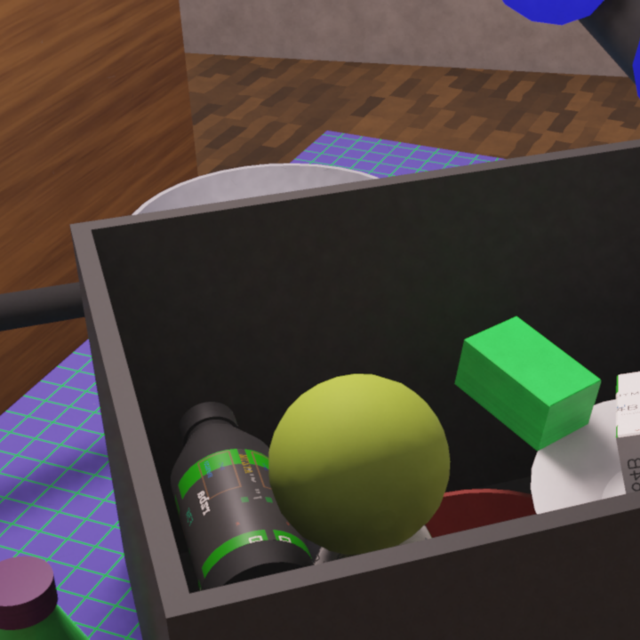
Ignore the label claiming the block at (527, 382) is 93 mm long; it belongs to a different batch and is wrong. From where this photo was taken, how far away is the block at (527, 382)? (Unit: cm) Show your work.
Real span ≈ 7.7 cm
Endpoints: (467, 338), (583, 426)
Apparent span = √((583 − 467)² + (426 − 338)²) = 146 px
Focal length ≈ 1410 px
Depth = focal length × real span / apparent span = 1410 × 7.7 / 146 = 74.4 cm
